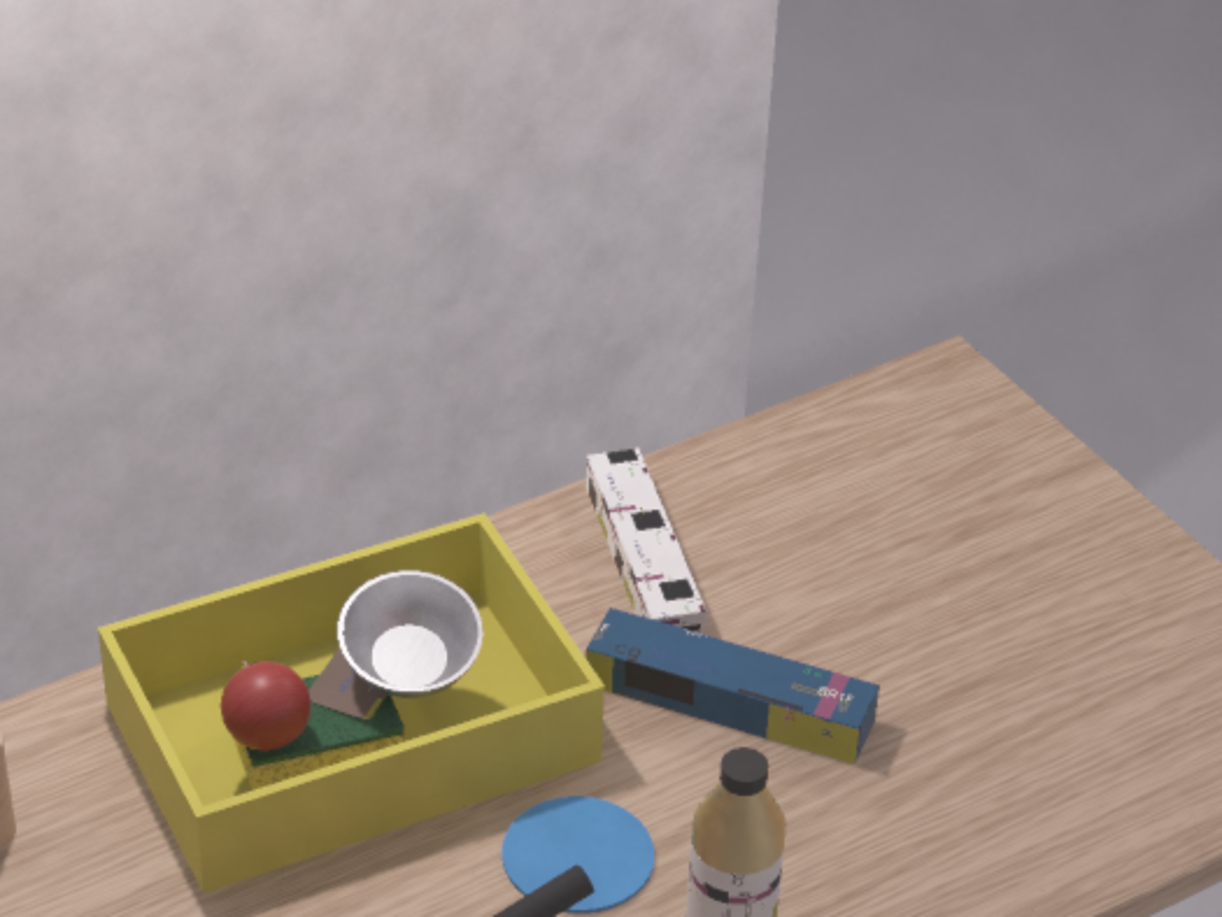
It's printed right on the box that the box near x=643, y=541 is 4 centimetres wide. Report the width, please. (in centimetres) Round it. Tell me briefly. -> 4 centimetres
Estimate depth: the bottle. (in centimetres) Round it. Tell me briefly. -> 156 centimetres.
